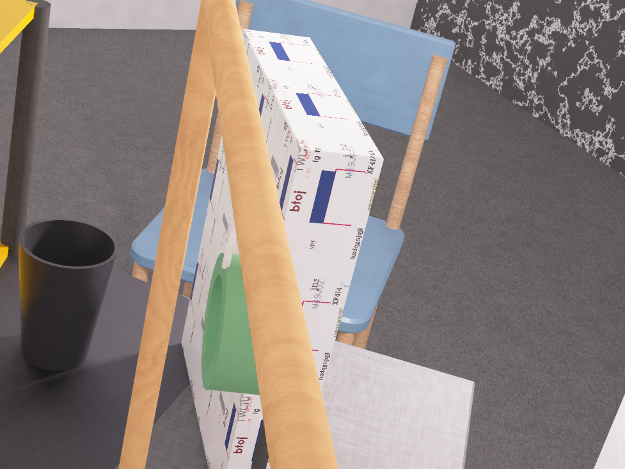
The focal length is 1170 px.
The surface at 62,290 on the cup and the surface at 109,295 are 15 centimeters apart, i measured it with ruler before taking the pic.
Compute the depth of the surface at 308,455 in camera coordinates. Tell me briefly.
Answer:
Depth: 23.6 centimeters.
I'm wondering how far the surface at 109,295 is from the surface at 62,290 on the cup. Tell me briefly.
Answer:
You said it's 15 centimeters.
